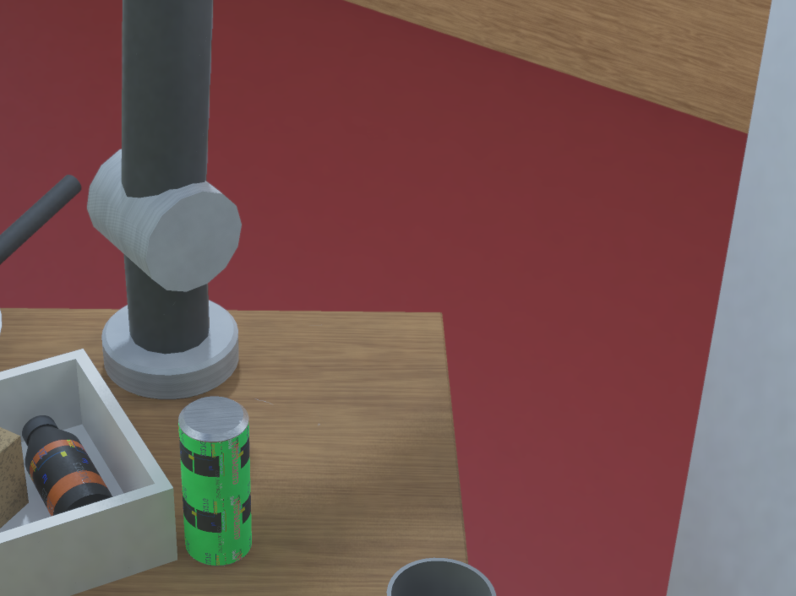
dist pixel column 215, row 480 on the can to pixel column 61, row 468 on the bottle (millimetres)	147
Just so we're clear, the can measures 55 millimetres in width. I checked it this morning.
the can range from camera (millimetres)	1262
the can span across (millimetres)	55
